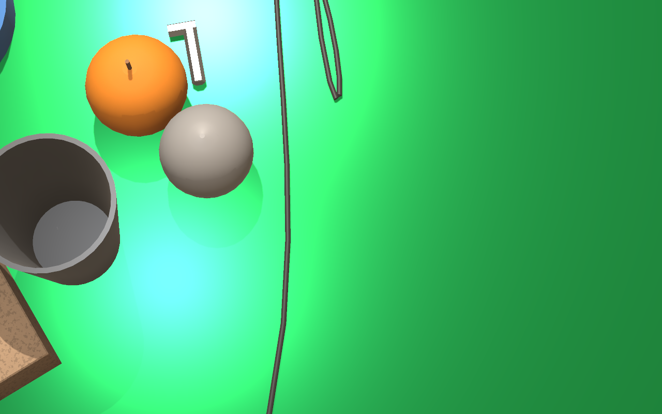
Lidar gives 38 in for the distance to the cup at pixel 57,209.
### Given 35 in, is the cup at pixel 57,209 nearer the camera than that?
No

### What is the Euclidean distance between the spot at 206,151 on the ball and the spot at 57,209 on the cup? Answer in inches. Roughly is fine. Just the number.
6

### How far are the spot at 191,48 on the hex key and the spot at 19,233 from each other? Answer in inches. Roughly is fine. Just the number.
8

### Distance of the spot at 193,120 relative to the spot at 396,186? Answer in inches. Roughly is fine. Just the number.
7

